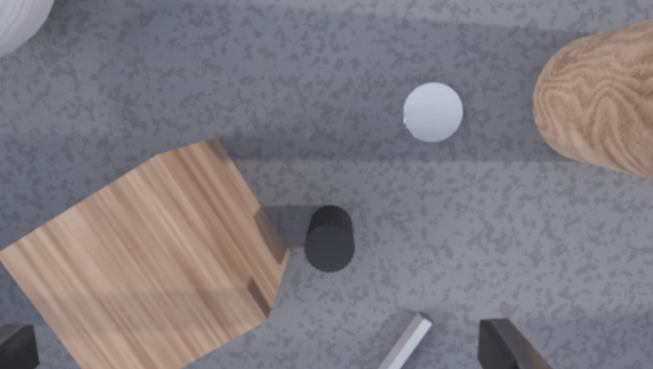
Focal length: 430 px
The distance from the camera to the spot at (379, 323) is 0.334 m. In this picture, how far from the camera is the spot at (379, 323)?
0.334 m
